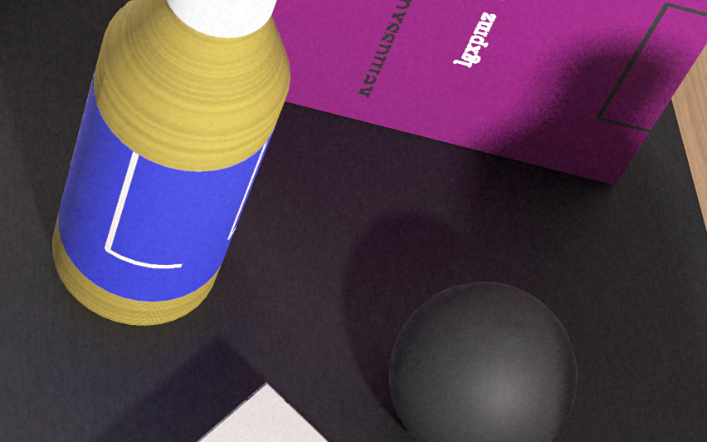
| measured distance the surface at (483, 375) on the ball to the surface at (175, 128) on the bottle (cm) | 12 |
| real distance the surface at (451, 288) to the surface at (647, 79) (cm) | 10 |
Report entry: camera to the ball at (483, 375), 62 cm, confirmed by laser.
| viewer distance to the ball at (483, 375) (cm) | 62 |
